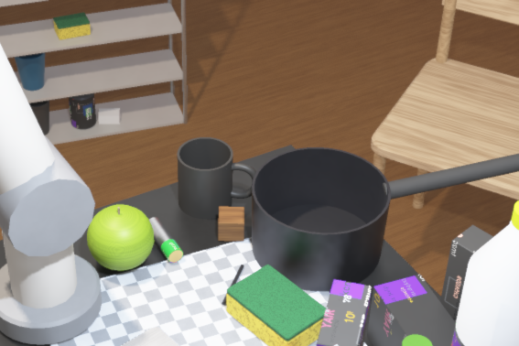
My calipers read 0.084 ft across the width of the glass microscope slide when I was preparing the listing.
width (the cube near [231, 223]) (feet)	0.1
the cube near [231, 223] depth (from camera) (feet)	4.5
